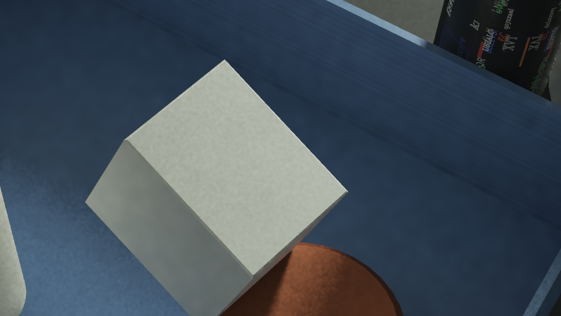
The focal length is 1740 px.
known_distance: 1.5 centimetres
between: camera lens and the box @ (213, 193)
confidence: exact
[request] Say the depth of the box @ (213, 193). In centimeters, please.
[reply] I think there's been a mix-up: it looks like 64.2 centimetres, not 1.5 centimetres.
